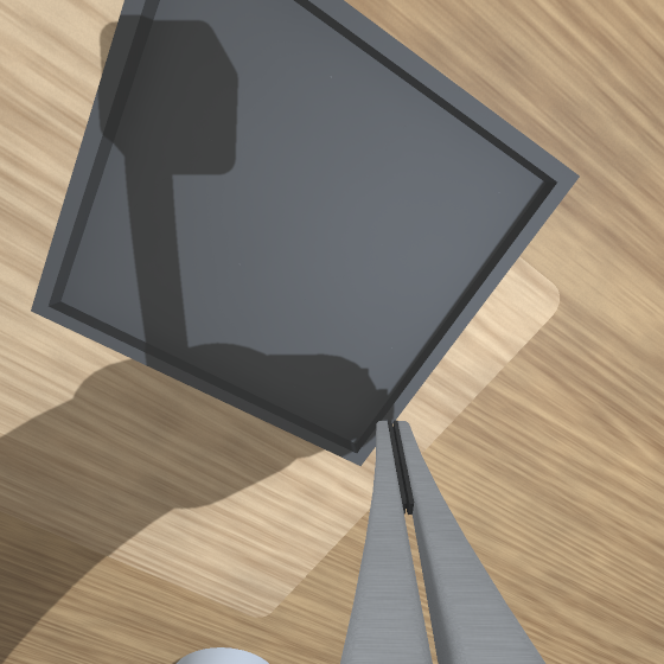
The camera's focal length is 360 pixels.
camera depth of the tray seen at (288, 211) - 0.164 m
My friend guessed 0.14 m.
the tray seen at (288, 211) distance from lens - 0.164 m
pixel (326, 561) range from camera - 0.251 m
